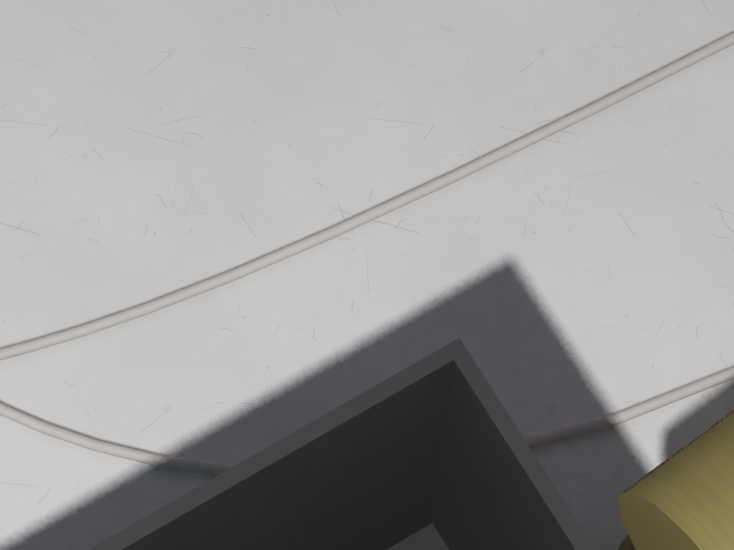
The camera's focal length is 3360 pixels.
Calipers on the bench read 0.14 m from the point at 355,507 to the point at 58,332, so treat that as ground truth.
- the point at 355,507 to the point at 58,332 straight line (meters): 0.14
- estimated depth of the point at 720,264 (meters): 1.08
